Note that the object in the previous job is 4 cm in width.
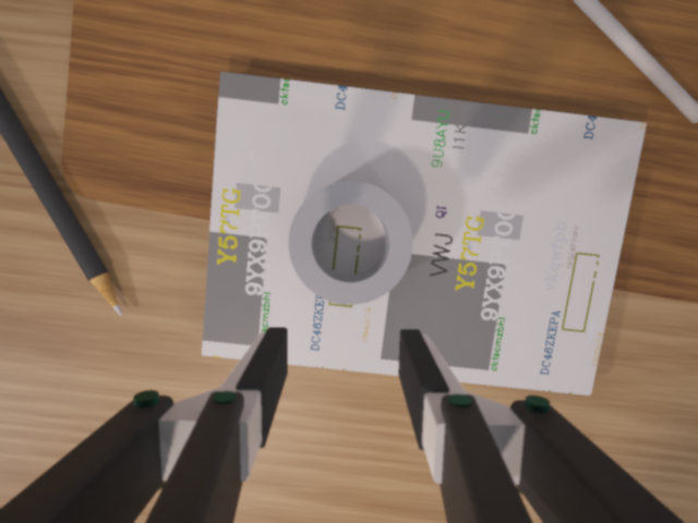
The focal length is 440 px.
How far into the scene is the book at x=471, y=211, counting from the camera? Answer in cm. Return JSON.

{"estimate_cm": 20}

